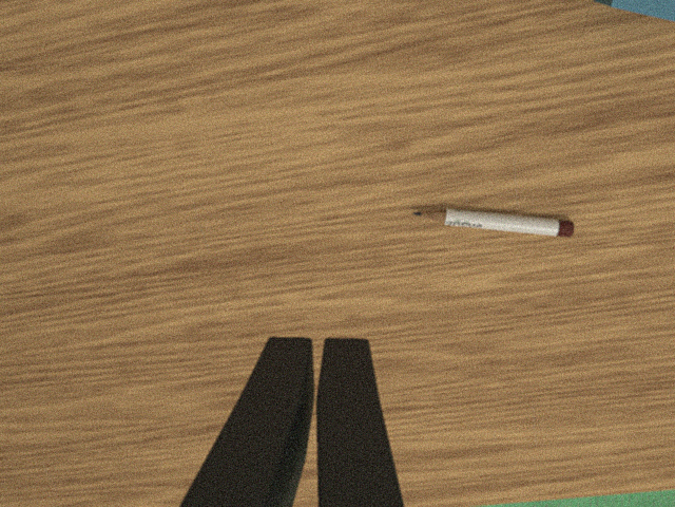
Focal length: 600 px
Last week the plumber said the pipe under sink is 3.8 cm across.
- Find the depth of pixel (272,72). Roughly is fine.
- 35 cm
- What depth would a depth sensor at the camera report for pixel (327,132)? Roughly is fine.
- 37 cm
